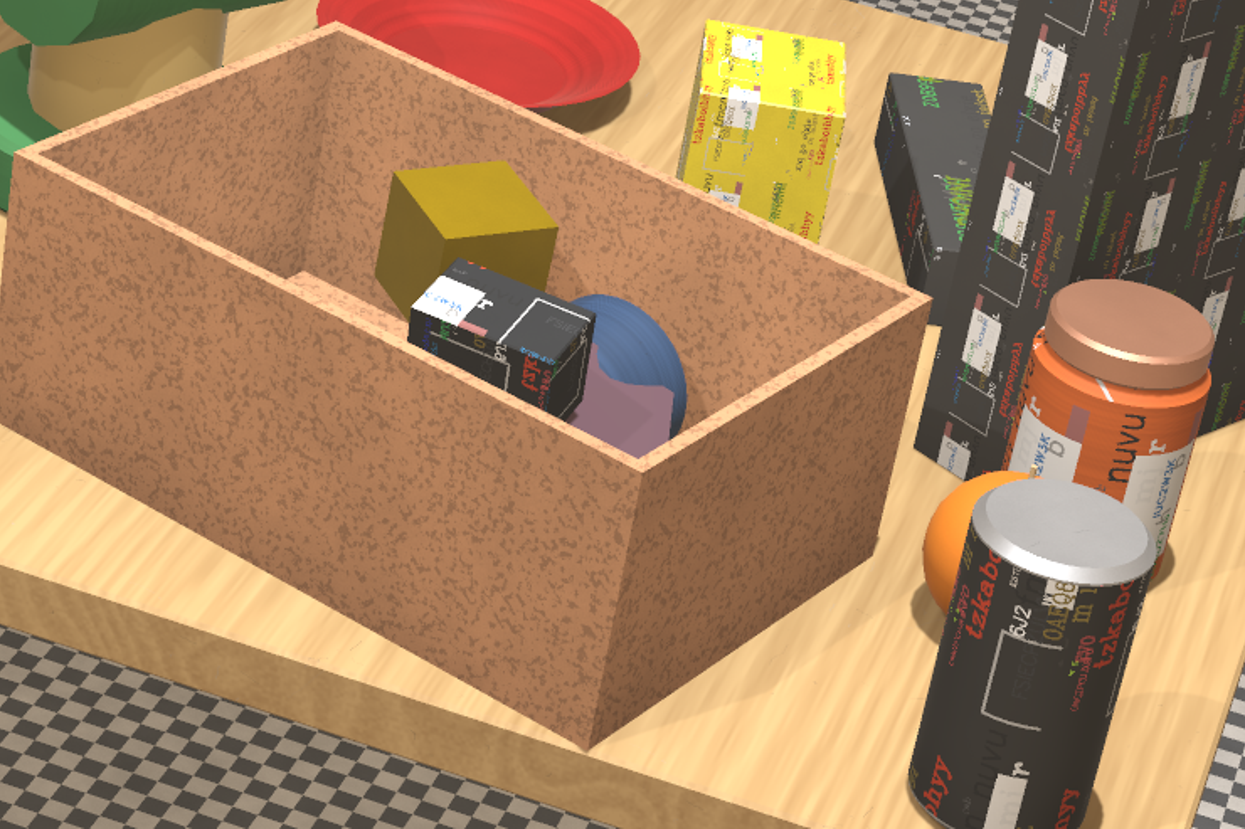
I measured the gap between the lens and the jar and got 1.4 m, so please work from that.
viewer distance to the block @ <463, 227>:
1.4 m
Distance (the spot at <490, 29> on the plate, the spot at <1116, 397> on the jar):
0.48 m
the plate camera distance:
1.8 m
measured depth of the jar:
1.4 m
